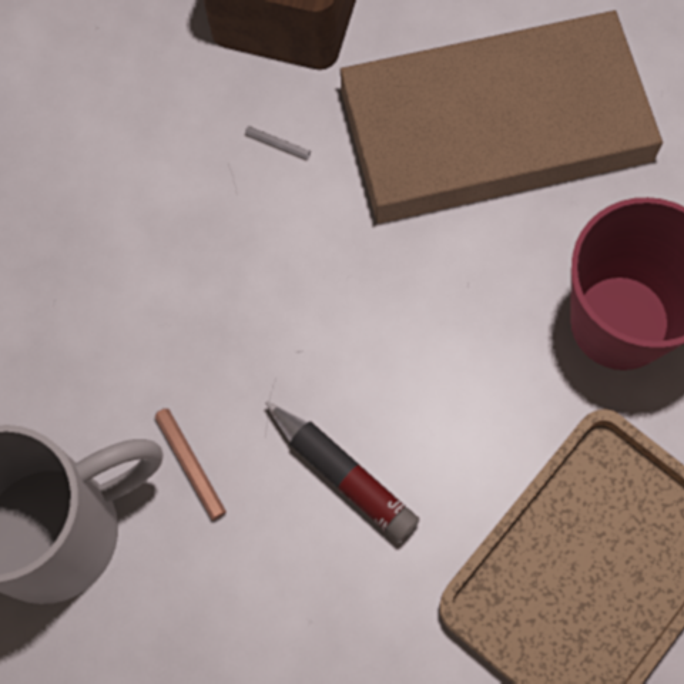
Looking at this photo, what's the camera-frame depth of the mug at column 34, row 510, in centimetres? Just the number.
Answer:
62
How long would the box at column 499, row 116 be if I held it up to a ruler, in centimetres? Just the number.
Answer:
16.5
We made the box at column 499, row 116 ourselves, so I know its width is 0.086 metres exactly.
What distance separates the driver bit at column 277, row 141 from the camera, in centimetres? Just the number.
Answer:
65
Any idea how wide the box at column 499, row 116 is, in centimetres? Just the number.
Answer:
8.6
